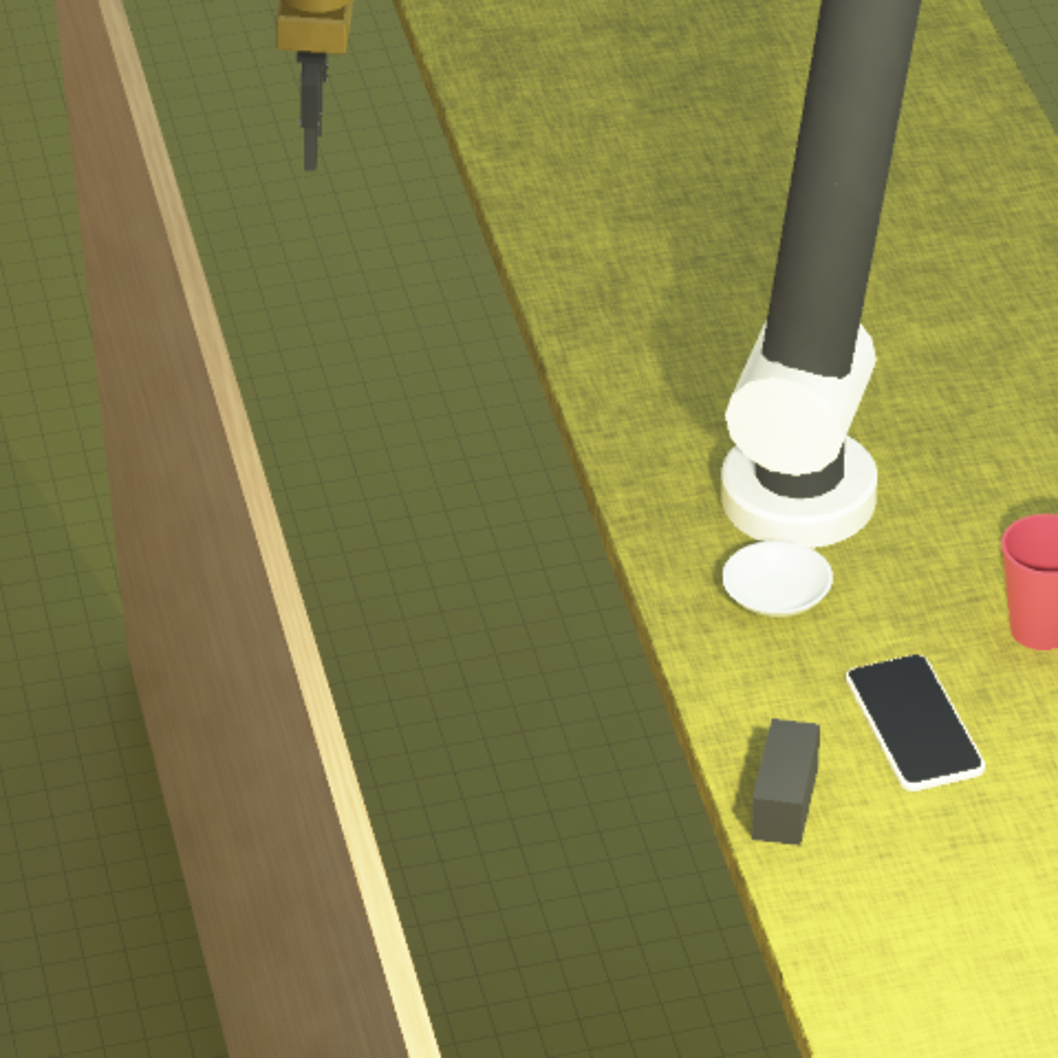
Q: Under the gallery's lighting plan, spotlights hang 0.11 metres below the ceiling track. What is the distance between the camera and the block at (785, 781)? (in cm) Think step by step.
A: Actual size ≈ 4.2 cm
Edge pixels: (760, 775), (811, 787)
Size in the image = √((811 - 760)² + (787 - 775)²) = 52 px
Focal length ≈ 4330 px
Distance from the camera = focal length × actual size / size in the image = 4330 × 4.2 / 52 = 349.7 cm
